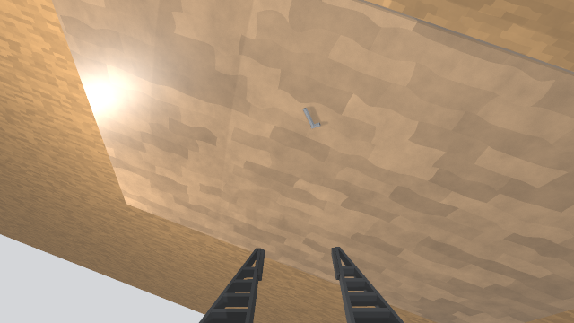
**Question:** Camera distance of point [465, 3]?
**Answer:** about 743 mm

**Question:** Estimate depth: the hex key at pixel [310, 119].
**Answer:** about 414 mm

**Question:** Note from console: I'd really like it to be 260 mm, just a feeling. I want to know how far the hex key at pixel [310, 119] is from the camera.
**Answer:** about 414 mm

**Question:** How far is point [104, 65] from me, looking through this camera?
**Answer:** about 460 mm

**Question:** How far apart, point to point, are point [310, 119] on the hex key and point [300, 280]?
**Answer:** about 2186 mm

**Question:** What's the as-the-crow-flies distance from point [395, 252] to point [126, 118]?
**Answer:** about 724 mm

